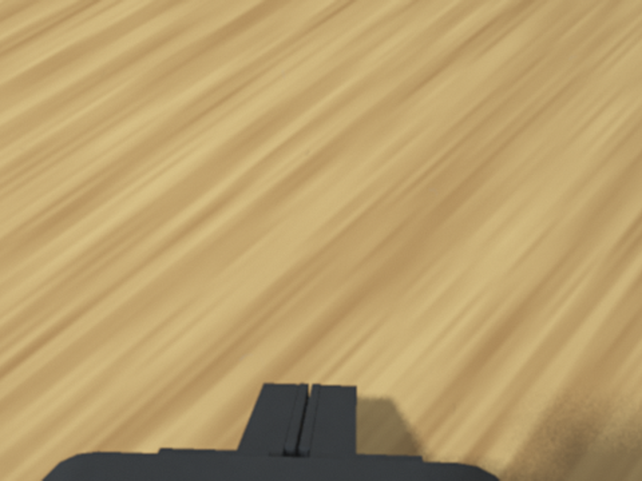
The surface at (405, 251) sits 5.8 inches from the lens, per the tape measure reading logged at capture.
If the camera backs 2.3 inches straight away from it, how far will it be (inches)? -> 8.1
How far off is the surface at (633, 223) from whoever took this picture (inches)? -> 5.9
